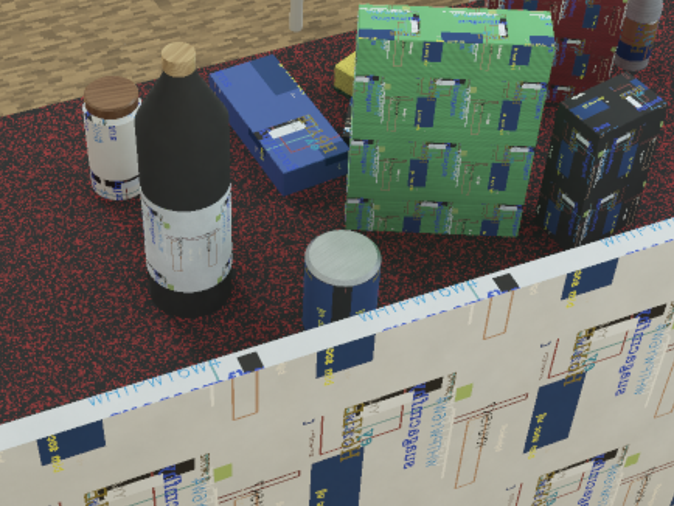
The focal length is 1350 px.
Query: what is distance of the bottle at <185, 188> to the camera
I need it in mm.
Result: 1244
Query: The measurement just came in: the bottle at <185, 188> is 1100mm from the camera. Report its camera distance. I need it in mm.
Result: 1100
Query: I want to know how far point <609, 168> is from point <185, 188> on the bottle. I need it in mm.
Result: 393
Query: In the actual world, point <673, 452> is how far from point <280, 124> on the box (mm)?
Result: 501
